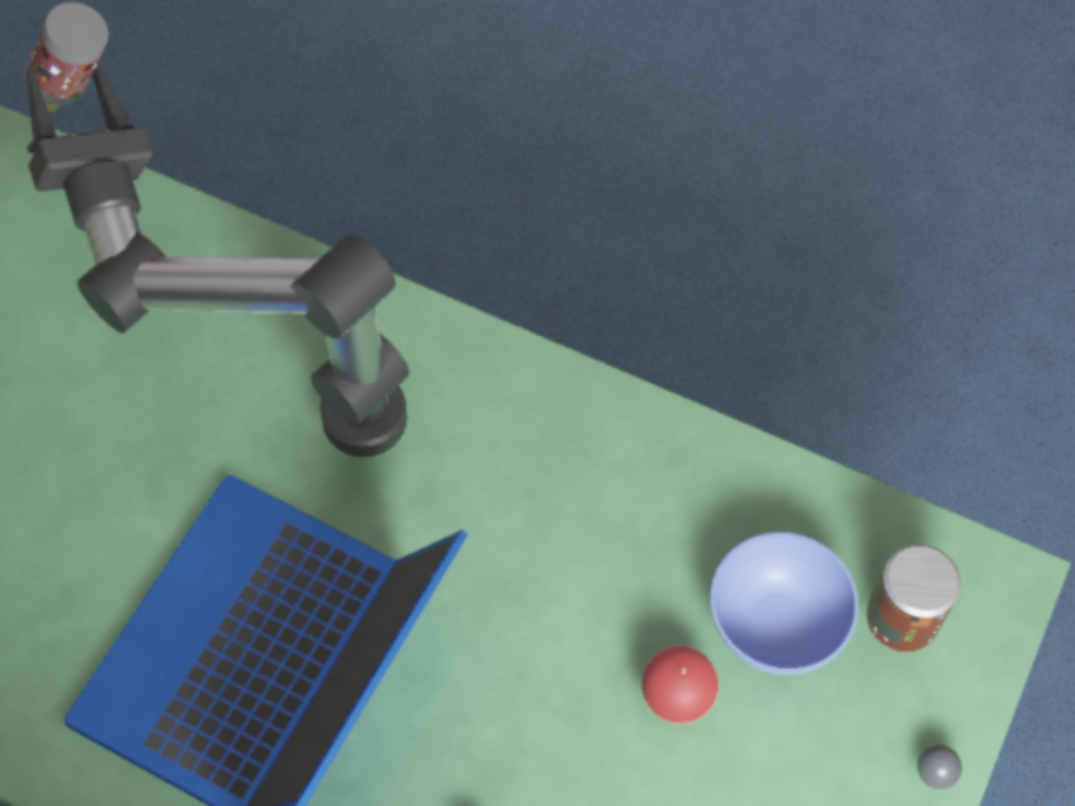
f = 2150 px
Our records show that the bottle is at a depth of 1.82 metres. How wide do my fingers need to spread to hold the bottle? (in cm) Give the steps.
Depth ~ 182.0 cm (as stated)
Endpoints: (35, 43), (93, 69)
Size in pixels = sqrt((93 - 35)**2 + (69 - 43)**2) = 64 px
True size = depth * size in pixels / focal length = 182.0 * 64 / 2150 = 5.4 cm
